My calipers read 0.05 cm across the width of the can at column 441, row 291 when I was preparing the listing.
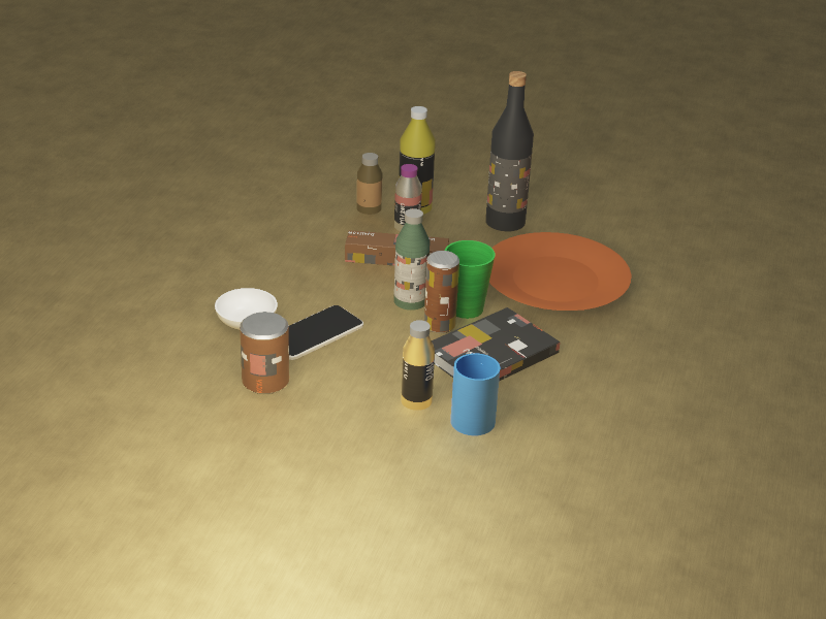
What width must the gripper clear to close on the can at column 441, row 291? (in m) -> 0.05 cm can't be right. It looks like about 0.05 m.
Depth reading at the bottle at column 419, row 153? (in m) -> 2.55 m
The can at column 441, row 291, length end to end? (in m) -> 0.14 m
